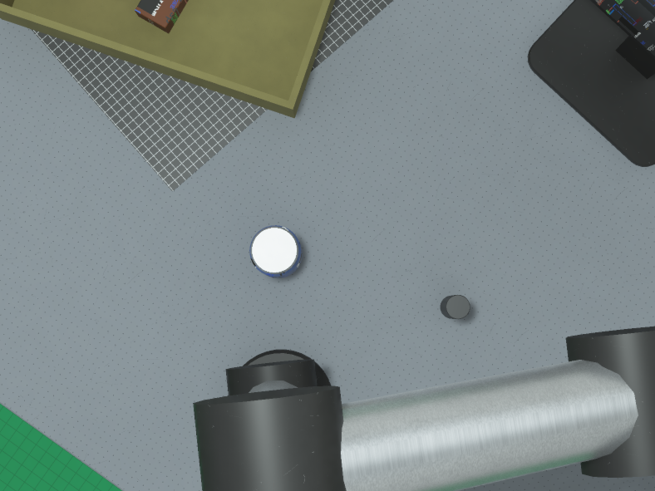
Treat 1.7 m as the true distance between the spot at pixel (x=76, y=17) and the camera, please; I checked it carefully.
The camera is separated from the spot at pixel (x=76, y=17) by 1.7 m.
